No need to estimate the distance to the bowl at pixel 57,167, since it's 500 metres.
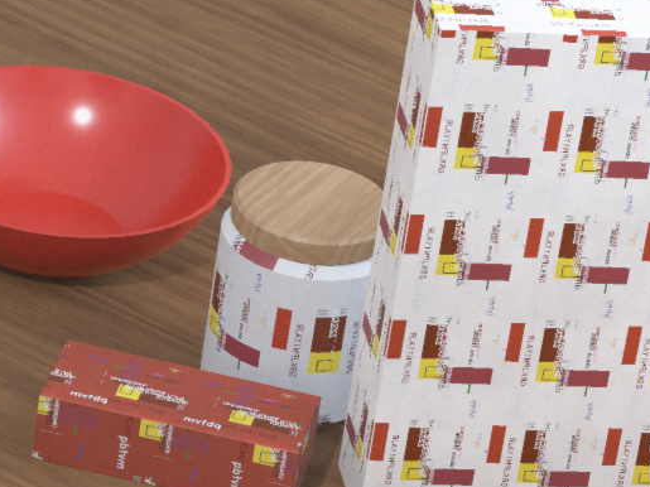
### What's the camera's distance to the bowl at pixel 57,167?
About 2.85 metres, going by the photo. Is 500 metres a typo?

